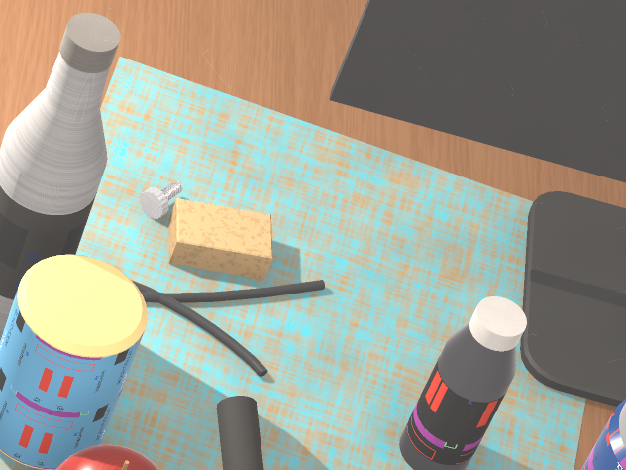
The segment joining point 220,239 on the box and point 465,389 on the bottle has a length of 0.2 m.
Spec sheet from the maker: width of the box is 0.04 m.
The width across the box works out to 0.04 m.
